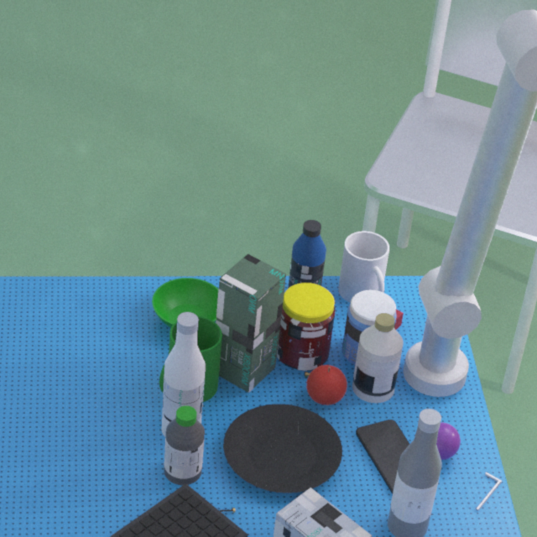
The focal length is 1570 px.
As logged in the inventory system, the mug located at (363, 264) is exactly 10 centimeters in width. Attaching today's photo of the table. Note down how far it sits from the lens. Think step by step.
Physical span ≈ 10.0 cm (given)
Endpoints: (342, 264), (385, 270)
Span in the image = √((385 - 342)² + (270 - 264)²) = 43 px
Depth = focal length × physical span / span in the image = 1570 × 10.0 / 43 = 365.1 cm
